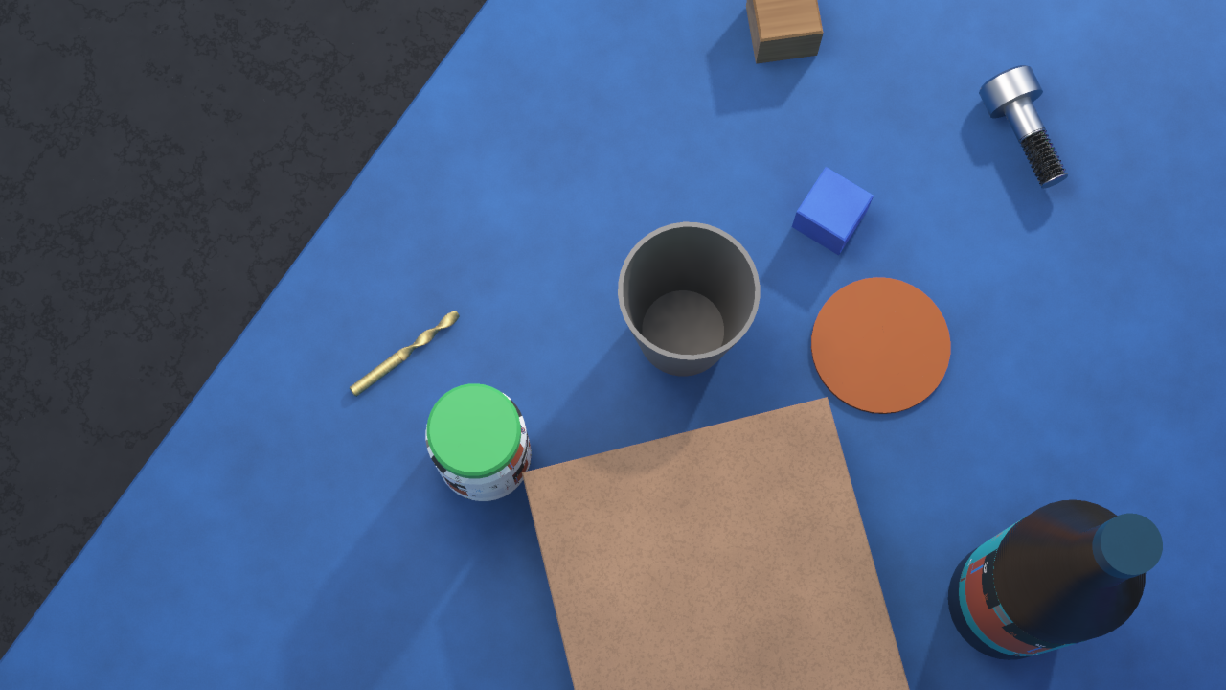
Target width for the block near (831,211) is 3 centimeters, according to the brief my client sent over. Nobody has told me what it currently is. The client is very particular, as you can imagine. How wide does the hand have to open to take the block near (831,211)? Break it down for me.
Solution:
Distance from the camera ≈ 123.1 cm
Opposite edges: (807, 195), (856, 225)
Span in the image = √((856 − 807)² + (225 − 195)²) = 57 px
Focal length ≈ 1890 px
Actual span = distance from the camera × span in the image ÷ focal length = 123.1 × 57 ÷ 1890 = 3.7 cm
